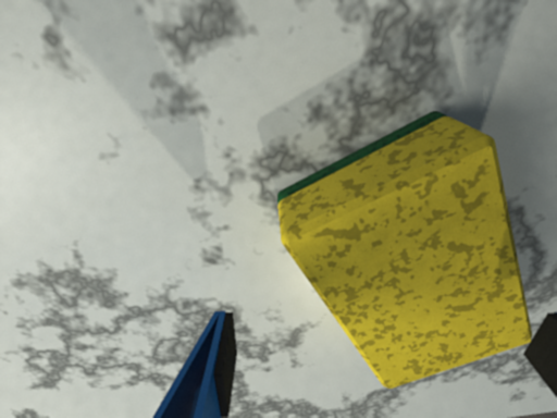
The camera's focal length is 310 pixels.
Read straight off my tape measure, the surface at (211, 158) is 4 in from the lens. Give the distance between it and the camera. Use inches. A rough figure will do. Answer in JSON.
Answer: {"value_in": 4}
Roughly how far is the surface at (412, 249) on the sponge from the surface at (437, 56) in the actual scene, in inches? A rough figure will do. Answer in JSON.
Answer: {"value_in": 2}
